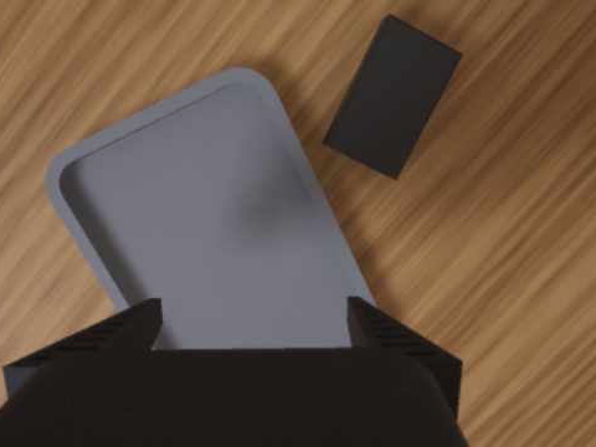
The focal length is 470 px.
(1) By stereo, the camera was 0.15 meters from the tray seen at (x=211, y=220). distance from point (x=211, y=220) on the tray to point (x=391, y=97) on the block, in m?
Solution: approx. 0.066 metres
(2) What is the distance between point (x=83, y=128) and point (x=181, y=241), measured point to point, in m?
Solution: approx. 0.045 metres
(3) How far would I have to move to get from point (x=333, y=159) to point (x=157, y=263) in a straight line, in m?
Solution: approx. 0.065 metres
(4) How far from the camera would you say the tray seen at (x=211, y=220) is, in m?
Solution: 0.15 metres
